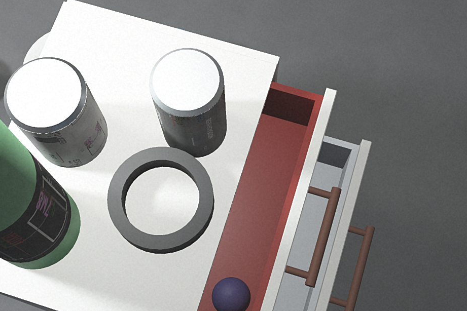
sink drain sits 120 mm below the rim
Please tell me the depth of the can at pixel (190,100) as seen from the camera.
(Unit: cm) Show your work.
True size ≈ 6.3 cm
Endpoints: (154, 105), (225, 100)
Size in the image = √((225 - 154)² + (105 - 100)²) = 71 px
Focal length ≈ 690 px
Distance = focal length · true size / size in the image = 690 · 6.3 / 71 = 61.2 cm
